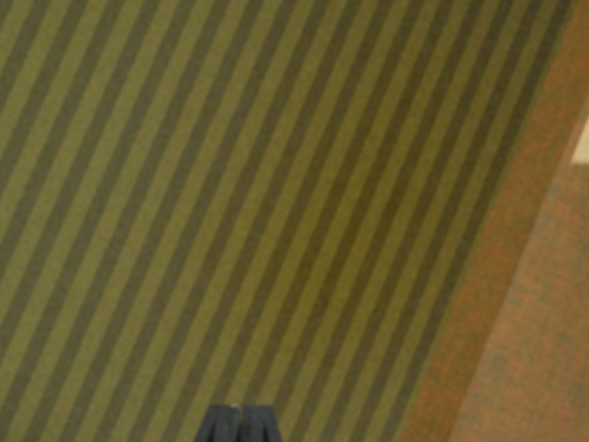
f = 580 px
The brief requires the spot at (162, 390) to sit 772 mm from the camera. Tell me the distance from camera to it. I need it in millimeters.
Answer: Around 853 mm
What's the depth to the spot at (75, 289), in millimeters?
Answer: Around 834 mm
